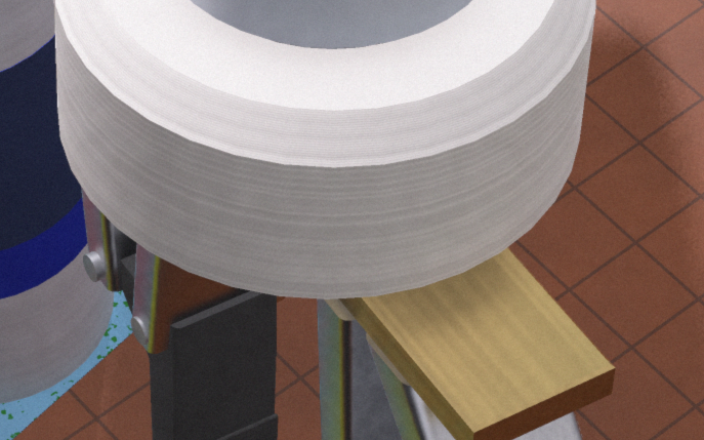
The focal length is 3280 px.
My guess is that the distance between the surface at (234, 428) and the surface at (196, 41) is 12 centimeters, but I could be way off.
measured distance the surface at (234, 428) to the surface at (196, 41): 12.4 centimeters
